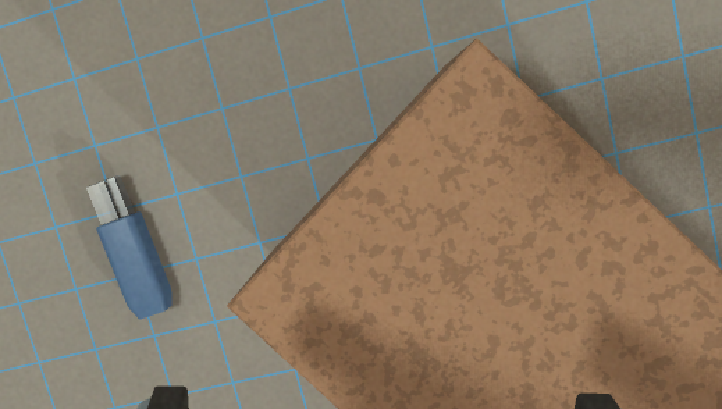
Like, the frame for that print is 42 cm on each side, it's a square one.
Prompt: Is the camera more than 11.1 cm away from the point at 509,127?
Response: yes

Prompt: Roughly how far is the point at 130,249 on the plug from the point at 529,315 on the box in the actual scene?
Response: 14.2 cm

